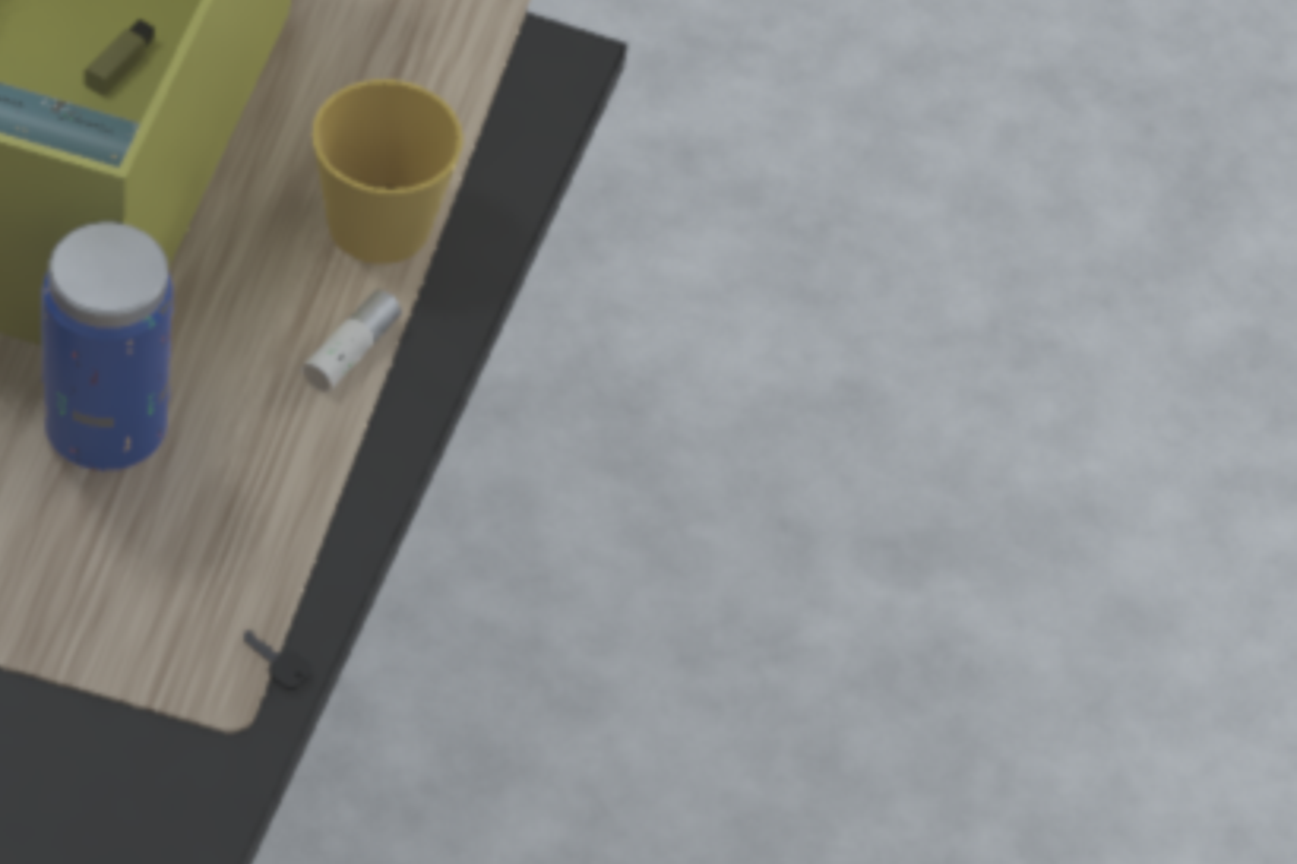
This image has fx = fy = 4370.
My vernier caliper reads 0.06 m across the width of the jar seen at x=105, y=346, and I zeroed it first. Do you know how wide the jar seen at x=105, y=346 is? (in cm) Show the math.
Physical size ≈ 6.0 cm (given)
No estimate is needed, so the answer is 6.0 cm.
